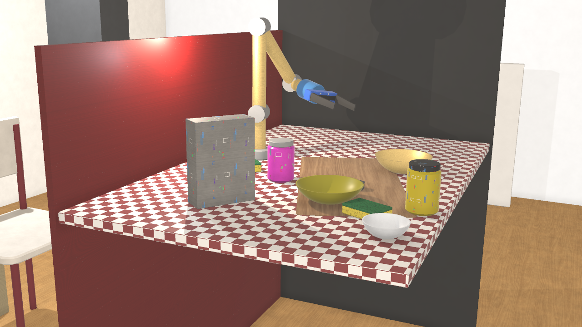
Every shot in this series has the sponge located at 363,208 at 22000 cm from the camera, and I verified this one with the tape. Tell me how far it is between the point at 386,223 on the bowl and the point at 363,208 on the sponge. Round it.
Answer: 8 cm
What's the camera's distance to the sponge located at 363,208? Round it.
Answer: About 148 cm, going by the photo. Is 22000 cm a typo?
